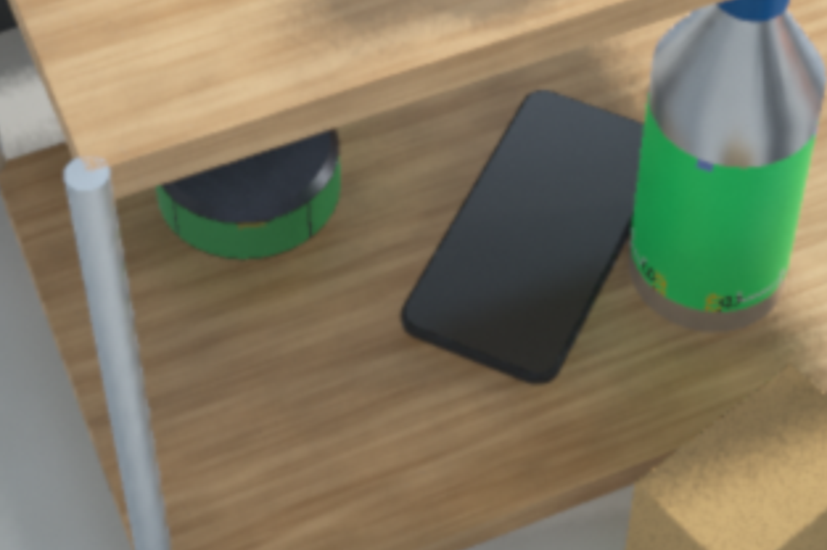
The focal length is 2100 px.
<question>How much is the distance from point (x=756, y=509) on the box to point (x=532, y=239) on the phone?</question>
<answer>0.2m</answer>
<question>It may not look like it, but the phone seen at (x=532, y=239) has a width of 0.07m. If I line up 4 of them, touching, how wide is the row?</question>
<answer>0.28m</answer>
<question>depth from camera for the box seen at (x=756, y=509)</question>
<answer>0.73m</answer>
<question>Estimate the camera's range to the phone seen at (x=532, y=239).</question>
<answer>0.89m</answer>
